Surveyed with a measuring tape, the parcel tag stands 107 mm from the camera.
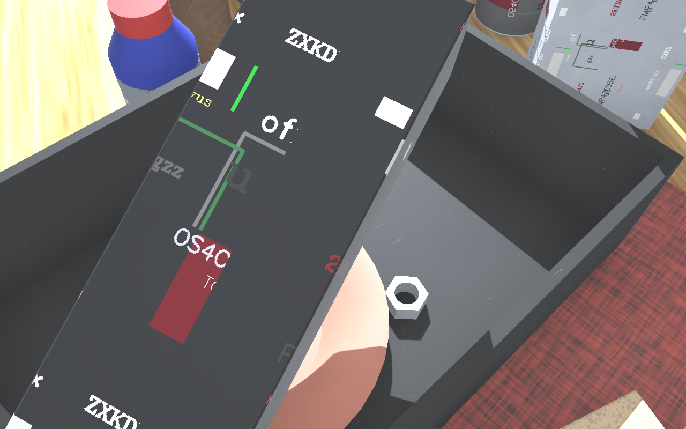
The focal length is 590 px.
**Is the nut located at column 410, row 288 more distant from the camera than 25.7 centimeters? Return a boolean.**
true

